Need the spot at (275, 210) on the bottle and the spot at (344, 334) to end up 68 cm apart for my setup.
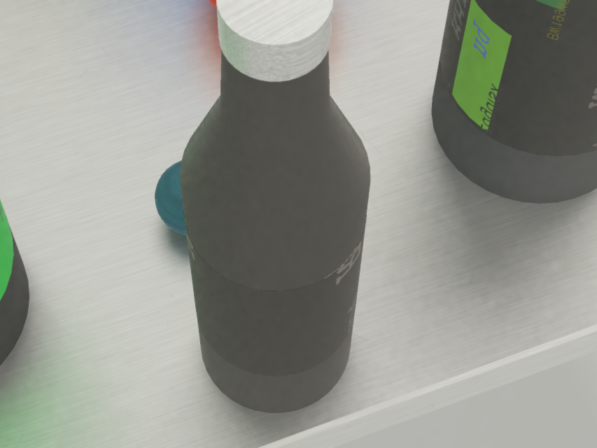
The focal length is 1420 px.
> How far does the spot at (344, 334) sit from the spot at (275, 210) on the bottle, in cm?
That's roughly 11.4cm.
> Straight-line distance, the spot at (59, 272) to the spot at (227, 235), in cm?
I'd say 17cm.
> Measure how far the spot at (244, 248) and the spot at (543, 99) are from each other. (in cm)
The distance is about 15.5cm.
